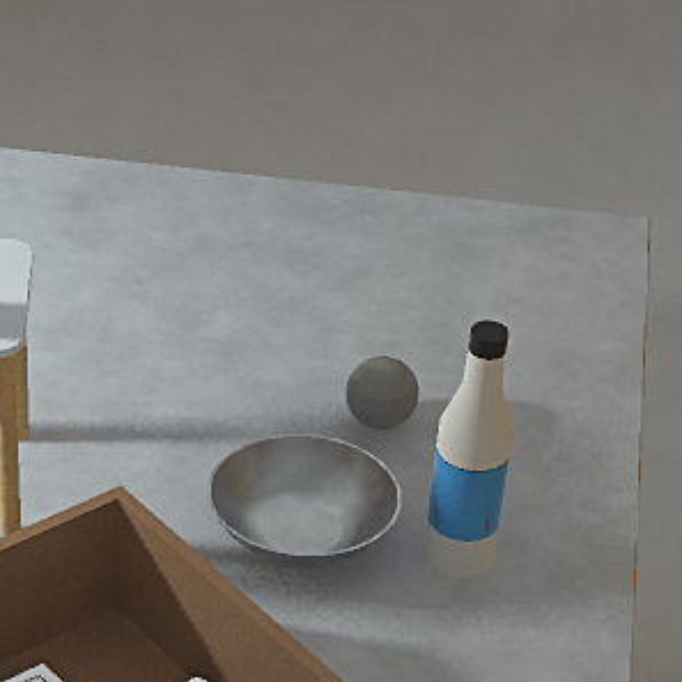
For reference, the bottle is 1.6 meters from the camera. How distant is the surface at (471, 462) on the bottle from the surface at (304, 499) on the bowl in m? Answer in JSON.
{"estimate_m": 0.18}
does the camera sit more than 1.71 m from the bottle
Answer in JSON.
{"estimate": false}
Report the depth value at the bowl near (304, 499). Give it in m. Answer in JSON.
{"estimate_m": 1.74}
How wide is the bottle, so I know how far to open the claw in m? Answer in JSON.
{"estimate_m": 0.05}
